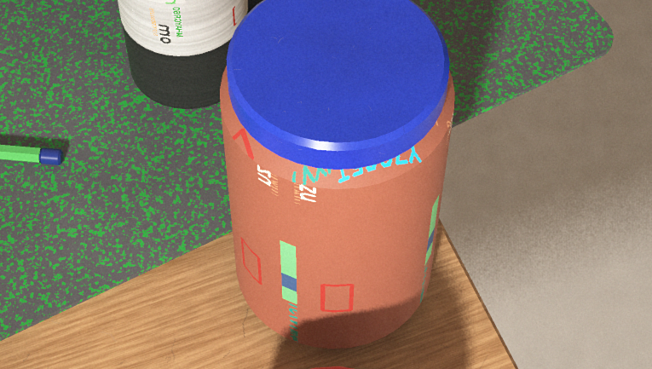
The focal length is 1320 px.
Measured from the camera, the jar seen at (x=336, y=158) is 452mm away.
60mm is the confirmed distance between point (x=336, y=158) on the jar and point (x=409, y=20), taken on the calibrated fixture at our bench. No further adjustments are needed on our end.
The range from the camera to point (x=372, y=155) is 431mm.
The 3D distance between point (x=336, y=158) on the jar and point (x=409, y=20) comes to 60mm.
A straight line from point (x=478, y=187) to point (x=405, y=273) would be 1088mm long.
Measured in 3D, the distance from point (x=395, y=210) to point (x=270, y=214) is 44mm.
